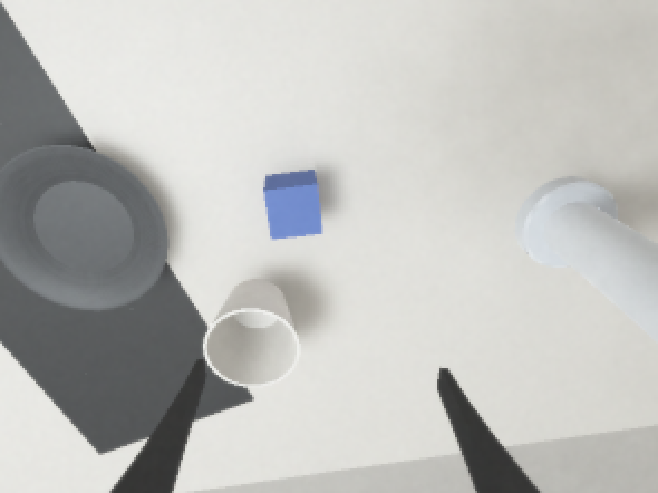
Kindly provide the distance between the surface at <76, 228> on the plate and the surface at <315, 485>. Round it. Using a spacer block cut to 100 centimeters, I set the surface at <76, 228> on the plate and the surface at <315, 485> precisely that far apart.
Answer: 100 centimeters
